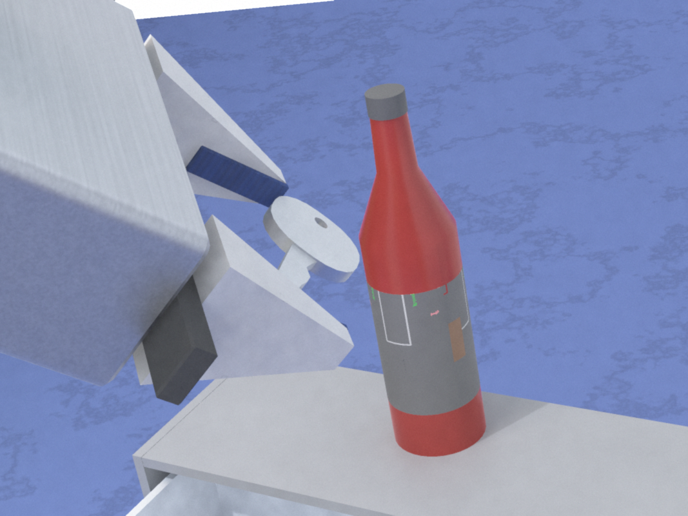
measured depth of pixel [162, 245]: 28.2cm
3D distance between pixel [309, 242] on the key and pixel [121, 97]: 7cm
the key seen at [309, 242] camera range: 36.3cm
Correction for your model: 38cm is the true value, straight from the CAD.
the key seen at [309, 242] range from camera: 38cm
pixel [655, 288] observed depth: 264.3cm
